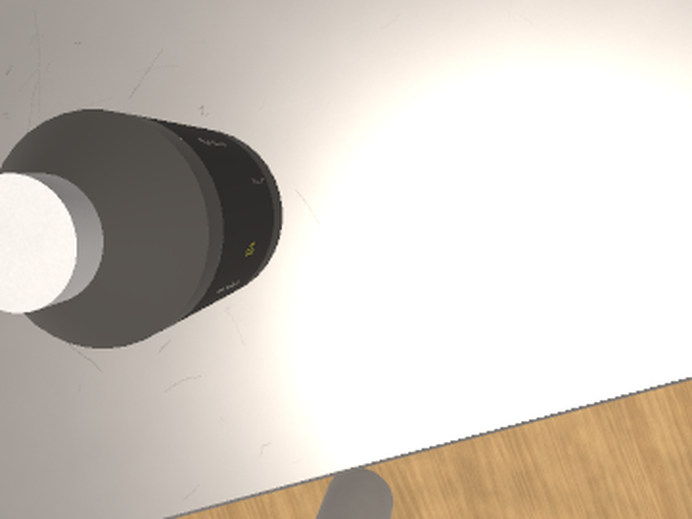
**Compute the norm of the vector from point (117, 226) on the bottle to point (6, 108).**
Around 0.15 m

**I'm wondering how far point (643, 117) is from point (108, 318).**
Around 0.18 m

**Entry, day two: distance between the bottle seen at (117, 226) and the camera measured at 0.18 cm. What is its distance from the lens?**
0.18 cm can't be right. It looks like about 0.18 m.

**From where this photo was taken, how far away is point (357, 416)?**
Around 0.29 m

